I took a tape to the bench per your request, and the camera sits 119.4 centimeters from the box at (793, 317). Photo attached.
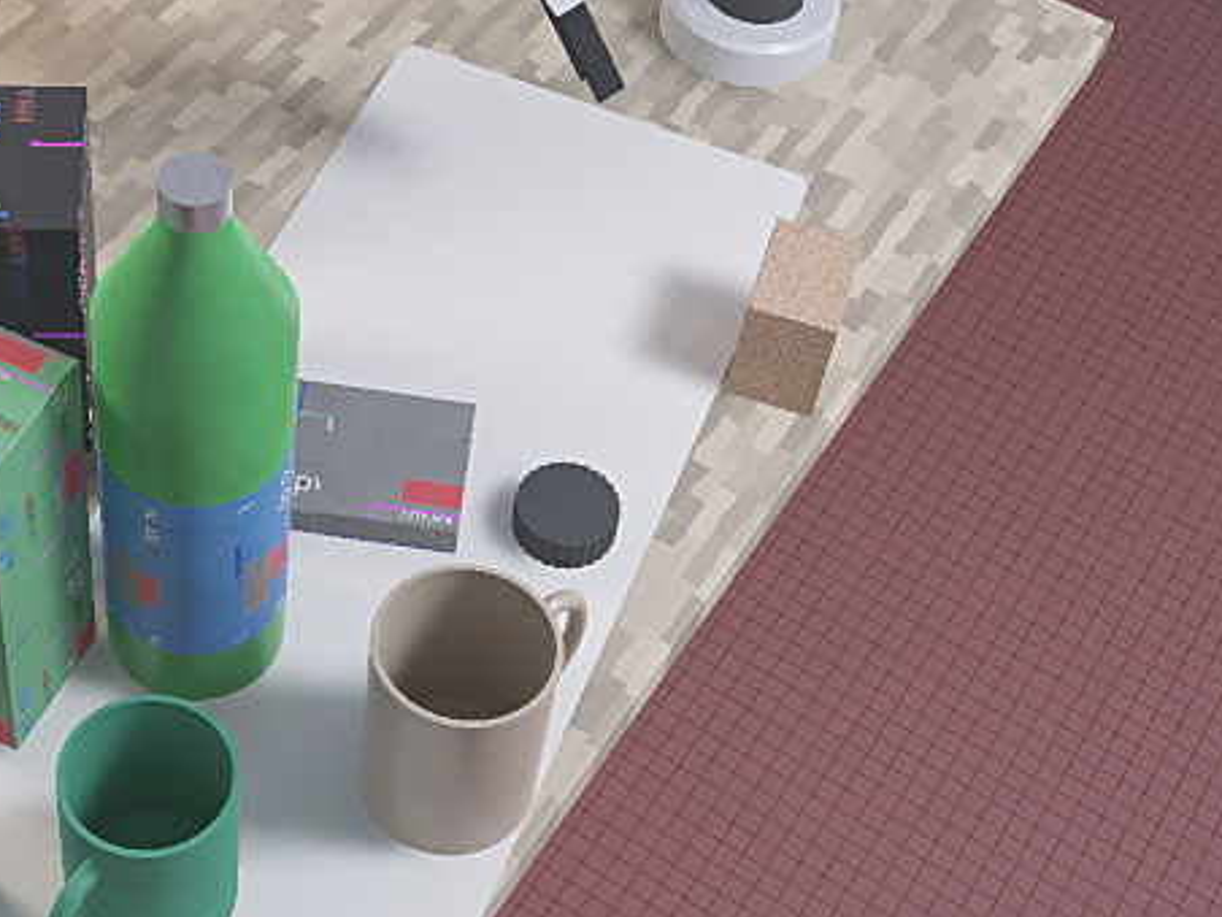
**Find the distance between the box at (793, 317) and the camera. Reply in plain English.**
It's 119.4 centimeters, as stated.

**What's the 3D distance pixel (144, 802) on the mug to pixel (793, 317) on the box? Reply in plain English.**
Straight line: 41.8 centimeters.

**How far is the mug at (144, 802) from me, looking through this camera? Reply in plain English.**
104.9 centimeters from the camera.

